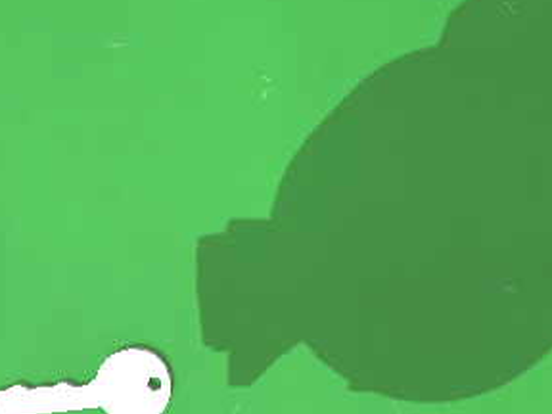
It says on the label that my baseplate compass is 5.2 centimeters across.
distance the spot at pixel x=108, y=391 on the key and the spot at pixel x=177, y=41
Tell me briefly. I get 9.4 centimeters.
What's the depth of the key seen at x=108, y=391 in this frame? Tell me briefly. Approximately 20.5 centimeters.
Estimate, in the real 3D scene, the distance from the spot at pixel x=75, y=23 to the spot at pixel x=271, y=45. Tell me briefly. Straight line: 5.2 centimeters.
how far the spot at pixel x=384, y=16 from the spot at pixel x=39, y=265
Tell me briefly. roughly 11.2 centimeters
